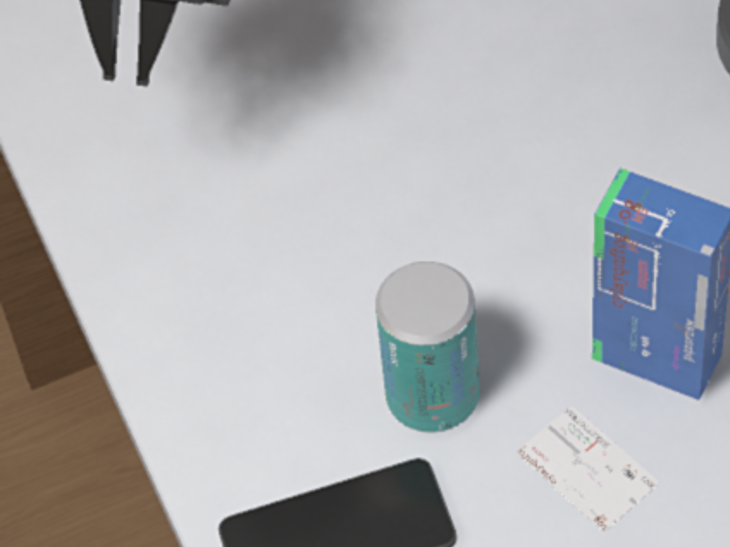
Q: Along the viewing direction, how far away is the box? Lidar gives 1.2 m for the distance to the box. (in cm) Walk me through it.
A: Distance from the camera = 120.0 cm (given)
No estimate is needed, so the answer is 120.0 cm.
